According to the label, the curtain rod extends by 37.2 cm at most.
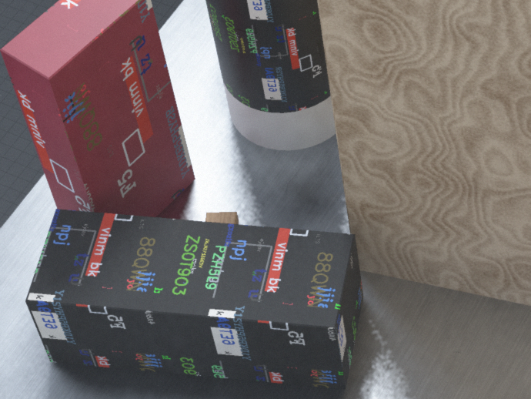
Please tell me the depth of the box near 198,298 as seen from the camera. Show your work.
Real size ≈ 9.6 cm
Endpoints: (187, 374), (201, 221)
Size in pixels = √((201 − 187)² + (374 − 221)²) = 154 px
Focal length ≈ 1750 px
Depth = focal length × real size / size in pixels = 1750 × 9.6 / 154 = 109.1 cm
